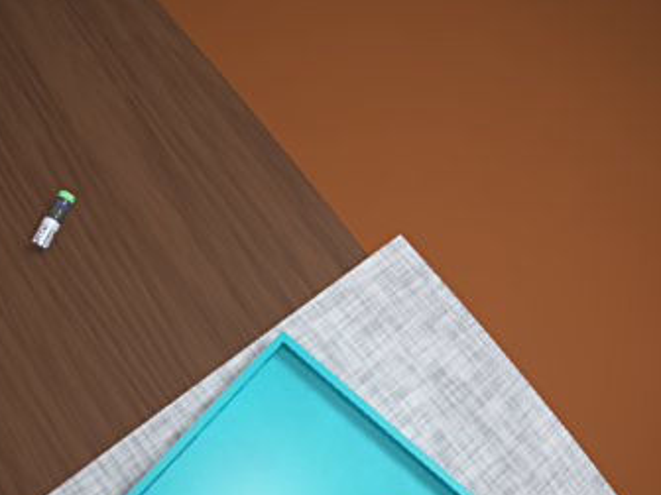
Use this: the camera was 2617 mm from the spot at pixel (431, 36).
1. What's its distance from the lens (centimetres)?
261.7
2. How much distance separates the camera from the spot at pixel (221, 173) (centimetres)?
70.8
